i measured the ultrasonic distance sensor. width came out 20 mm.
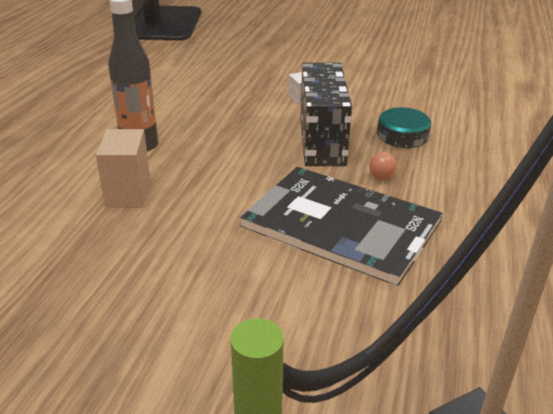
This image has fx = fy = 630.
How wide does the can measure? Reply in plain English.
Somewhere near 83 mm.
